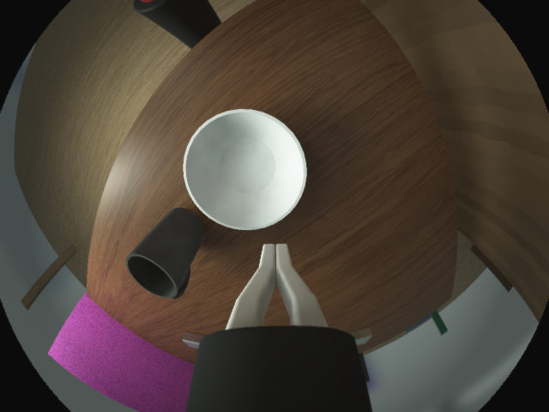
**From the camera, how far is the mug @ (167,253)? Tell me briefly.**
Estimated at 15.5 cm.

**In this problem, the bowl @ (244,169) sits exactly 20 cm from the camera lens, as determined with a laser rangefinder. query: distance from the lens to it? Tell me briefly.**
20 cm.

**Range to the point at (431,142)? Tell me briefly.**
17.8 cm.

